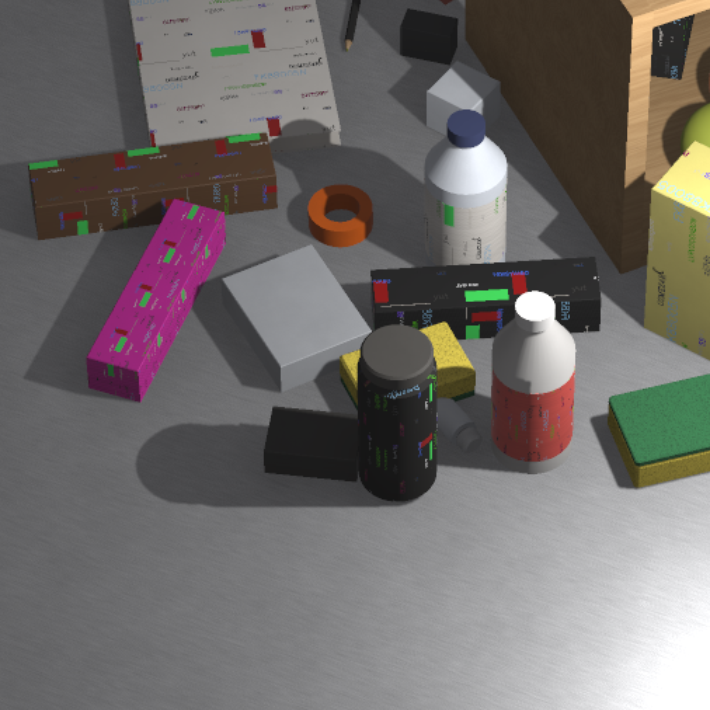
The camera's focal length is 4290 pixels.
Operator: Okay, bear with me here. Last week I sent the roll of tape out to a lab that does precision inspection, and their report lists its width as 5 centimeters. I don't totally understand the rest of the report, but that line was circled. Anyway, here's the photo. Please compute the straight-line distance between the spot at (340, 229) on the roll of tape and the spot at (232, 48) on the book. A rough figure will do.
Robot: 22 centimeters
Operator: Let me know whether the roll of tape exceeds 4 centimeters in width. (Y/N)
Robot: Y
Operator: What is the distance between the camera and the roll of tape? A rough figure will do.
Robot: 339 centimeters
